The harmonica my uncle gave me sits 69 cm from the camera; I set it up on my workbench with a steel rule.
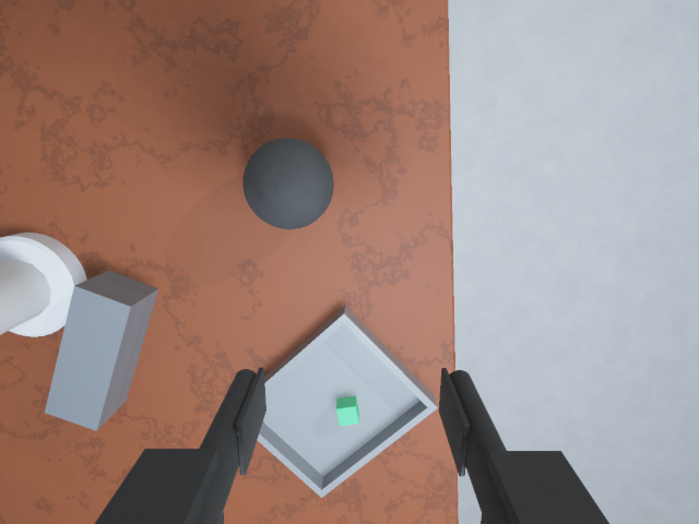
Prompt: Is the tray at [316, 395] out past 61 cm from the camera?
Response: No

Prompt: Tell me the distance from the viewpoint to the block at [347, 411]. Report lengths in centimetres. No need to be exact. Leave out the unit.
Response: 37

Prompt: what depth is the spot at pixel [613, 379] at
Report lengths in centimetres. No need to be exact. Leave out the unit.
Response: 117

